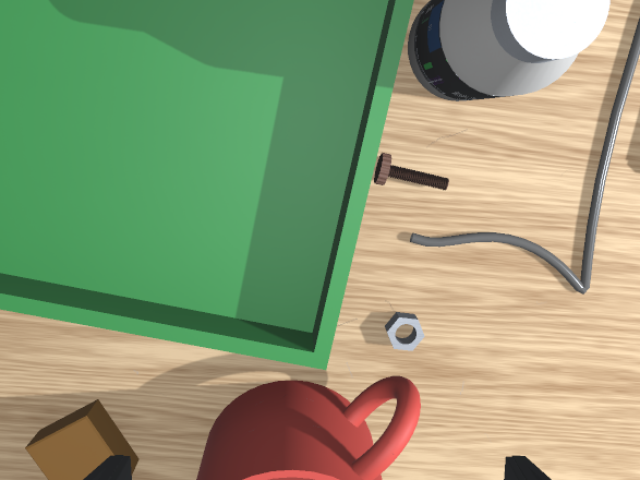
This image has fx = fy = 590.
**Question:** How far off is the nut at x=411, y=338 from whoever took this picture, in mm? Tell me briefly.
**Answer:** 285 mm.

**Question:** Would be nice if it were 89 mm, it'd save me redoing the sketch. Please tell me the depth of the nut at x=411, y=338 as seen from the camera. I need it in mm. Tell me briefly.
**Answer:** Approximately 285 mm.

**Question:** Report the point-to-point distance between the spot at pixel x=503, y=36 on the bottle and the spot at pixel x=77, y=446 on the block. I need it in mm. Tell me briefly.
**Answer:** Somewhere around 250 mm.

